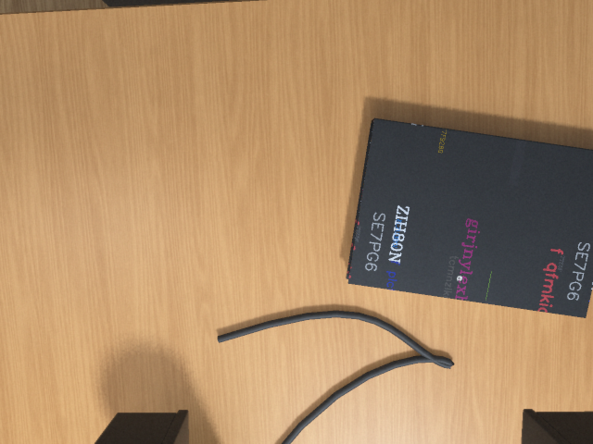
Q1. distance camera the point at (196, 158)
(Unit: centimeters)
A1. 33.9 centimeters.

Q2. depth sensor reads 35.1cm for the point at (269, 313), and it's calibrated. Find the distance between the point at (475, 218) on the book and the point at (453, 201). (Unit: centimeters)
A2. 2.2 centimeters.

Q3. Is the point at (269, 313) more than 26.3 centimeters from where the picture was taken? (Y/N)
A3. Y.

